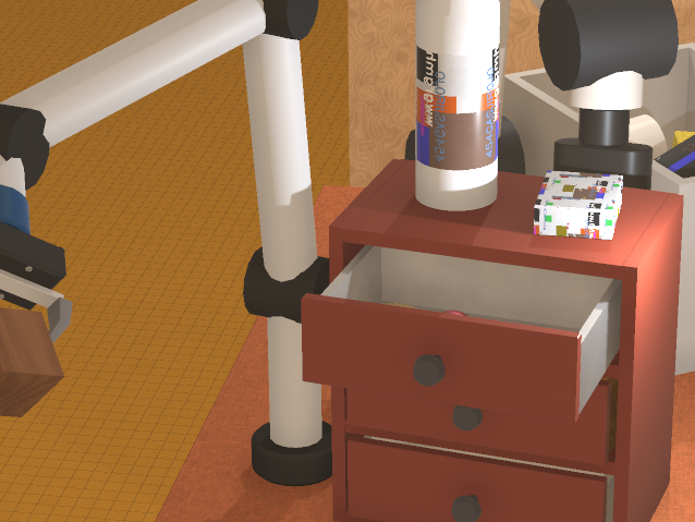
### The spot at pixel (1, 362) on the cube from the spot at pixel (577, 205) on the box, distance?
approximately 0.6 metres

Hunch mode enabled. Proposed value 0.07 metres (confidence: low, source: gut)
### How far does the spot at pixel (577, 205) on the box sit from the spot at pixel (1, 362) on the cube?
approximately 0.6 metres

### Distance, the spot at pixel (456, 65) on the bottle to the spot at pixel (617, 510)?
approximately 0.43 metres

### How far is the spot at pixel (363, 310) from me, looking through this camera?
approximately 2.11 metres

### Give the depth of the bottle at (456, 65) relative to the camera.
approximately 2.21 metres

